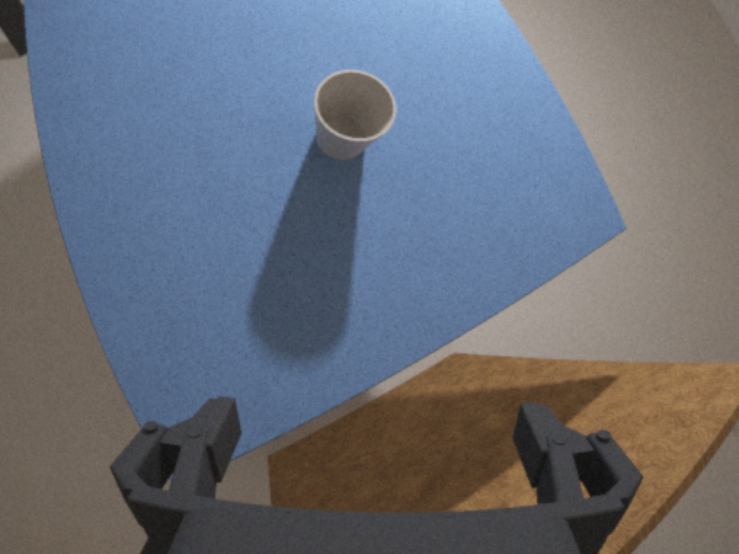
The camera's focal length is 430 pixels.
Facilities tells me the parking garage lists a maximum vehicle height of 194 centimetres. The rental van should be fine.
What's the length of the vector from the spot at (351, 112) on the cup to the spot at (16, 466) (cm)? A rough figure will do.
154 centimetres
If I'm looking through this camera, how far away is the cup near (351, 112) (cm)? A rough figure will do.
46 centimetres
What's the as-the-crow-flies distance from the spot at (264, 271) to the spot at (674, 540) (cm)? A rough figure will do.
258 centimetres
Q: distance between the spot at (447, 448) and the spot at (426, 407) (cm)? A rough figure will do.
28 centimetres
